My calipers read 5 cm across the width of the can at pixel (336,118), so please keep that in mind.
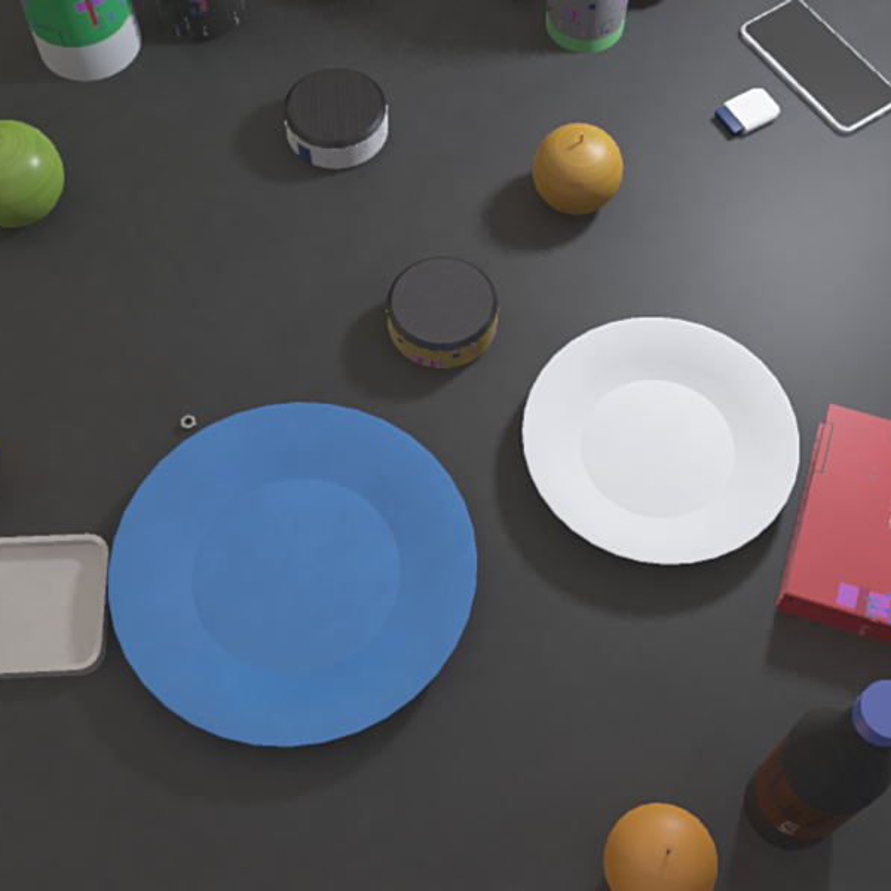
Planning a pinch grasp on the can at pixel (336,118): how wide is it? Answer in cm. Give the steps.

Actual size ~ 5.0 cm (your figure)
Answer: 5.0 cm
